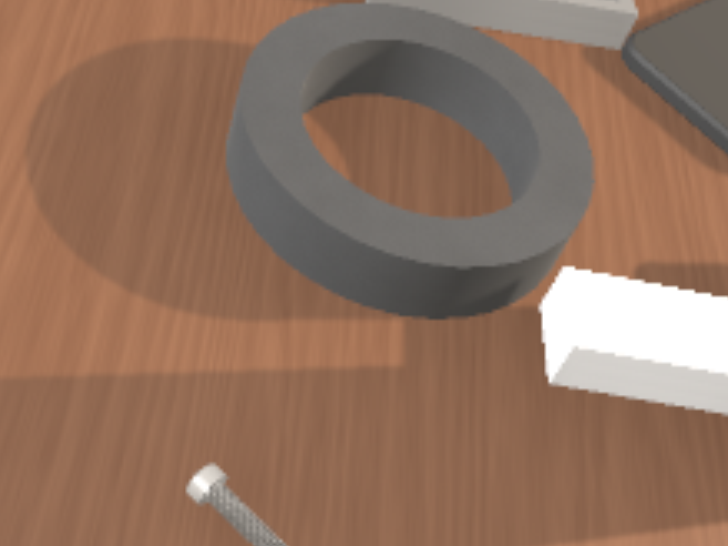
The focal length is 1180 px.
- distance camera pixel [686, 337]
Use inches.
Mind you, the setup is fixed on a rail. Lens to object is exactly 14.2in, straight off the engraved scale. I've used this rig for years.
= 14.2
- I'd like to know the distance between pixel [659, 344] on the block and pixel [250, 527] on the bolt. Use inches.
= 5.5
